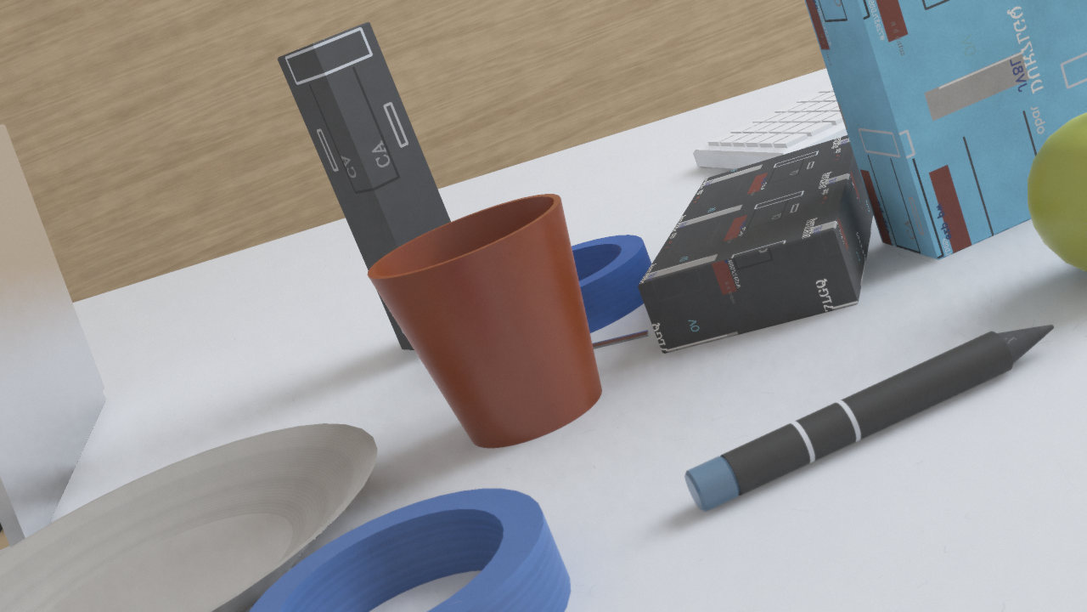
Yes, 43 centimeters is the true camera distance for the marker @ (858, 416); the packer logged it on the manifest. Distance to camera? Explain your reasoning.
Distance ≈ 43.0 cm (given)
No estimate is needed, so the answer is 43.0 cm.
